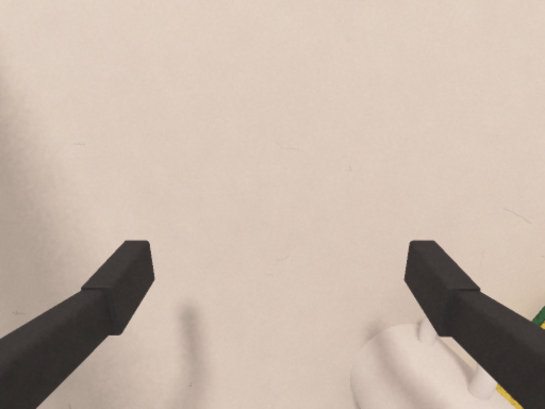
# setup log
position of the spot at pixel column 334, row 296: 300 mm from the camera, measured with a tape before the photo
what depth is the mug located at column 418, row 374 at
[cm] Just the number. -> 26.6
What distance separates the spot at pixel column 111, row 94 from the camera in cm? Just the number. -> 22.7
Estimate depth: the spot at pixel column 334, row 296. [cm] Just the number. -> 30
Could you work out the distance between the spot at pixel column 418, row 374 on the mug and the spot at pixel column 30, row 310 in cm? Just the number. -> 29.8
